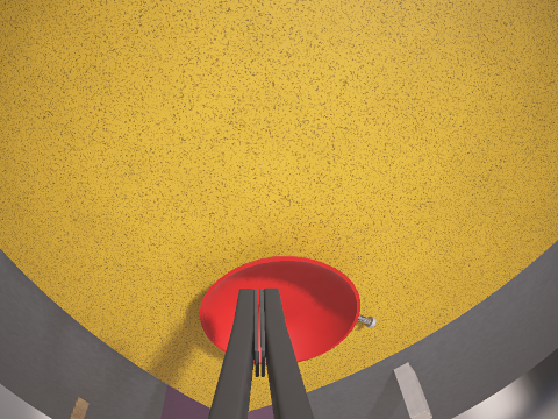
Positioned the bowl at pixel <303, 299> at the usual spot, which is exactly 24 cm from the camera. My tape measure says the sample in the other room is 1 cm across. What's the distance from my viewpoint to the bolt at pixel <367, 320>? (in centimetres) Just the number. 25.5
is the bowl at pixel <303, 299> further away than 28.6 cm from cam No.
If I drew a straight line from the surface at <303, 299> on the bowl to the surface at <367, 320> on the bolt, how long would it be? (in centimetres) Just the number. 6.9
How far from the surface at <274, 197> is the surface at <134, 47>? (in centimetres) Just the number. 13.2
